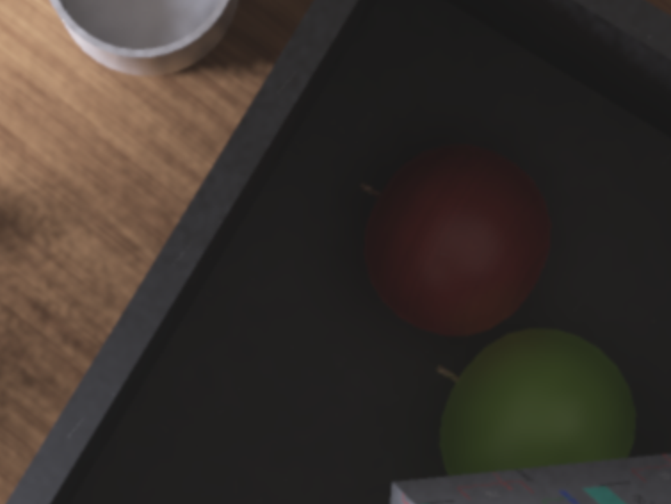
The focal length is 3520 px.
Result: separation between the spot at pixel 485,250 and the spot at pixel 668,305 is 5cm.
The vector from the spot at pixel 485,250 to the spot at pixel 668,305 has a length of 5cm.
